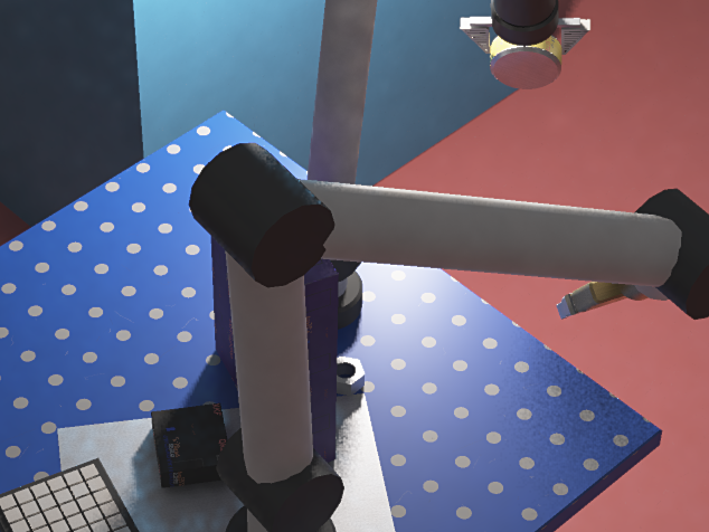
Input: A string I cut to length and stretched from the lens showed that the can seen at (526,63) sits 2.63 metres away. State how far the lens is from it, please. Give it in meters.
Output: 2.63 m.
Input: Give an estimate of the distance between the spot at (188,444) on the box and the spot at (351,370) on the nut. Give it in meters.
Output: 0.22 m.
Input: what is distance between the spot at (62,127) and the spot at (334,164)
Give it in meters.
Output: 1.02 m.
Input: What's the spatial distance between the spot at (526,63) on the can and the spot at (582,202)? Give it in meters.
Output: 1.09 m.
